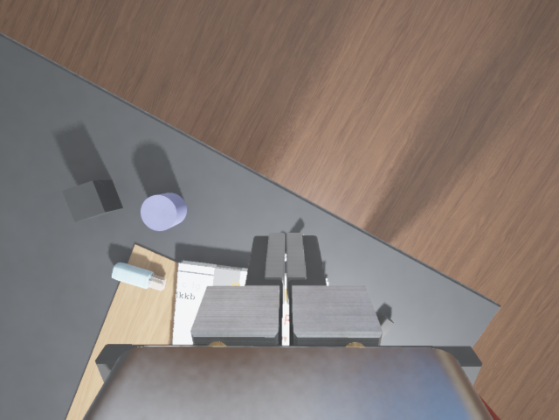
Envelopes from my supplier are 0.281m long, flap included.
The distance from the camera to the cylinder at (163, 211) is 0.267m.
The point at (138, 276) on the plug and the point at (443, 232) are 1.272m apart.
